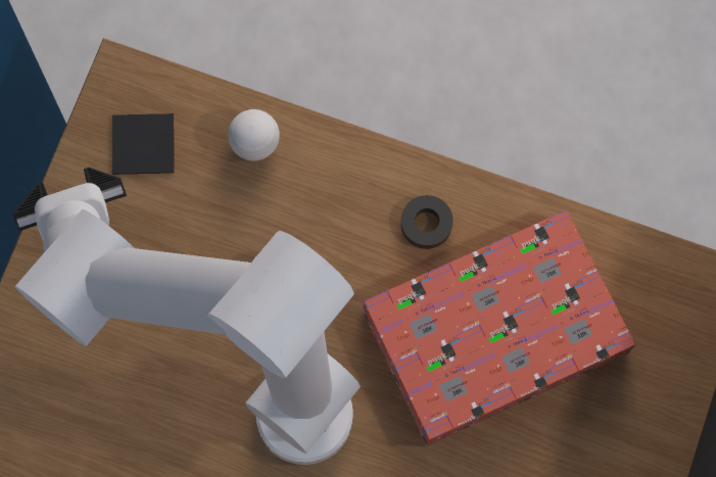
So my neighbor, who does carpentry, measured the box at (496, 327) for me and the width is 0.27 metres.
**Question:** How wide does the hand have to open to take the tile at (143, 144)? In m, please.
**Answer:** 0.11 metres.

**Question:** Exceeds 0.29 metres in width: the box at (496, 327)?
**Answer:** No.

